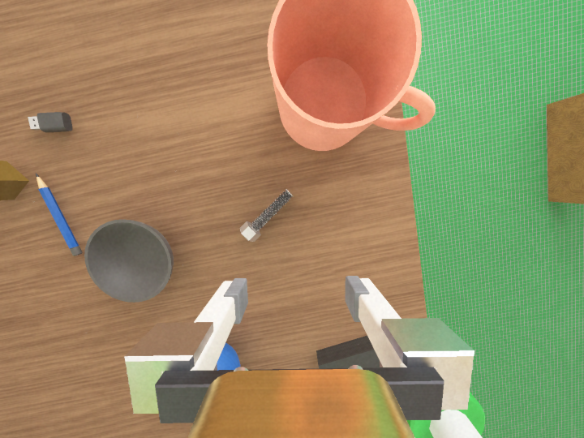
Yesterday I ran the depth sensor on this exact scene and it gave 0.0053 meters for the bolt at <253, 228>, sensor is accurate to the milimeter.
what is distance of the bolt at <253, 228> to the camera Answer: Roughly 0.229 meters. The 0.0053 meters figure must have the wrong number or unit.
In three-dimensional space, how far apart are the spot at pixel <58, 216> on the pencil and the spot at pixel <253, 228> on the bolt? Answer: Around 0.215 meters
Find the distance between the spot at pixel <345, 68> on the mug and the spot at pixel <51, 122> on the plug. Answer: Around 0.299 meters
